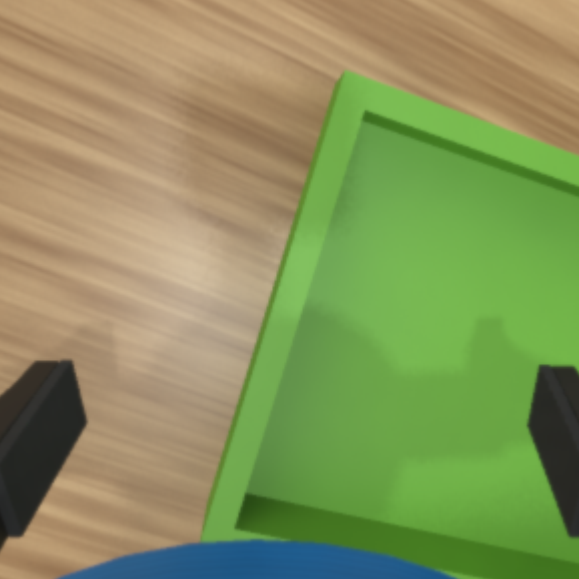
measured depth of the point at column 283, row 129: 139 millimetres.
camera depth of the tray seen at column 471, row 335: 146 millimetres.
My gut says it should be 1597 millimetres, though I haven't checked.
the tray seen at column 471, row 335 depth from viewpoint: 146 millimetres.
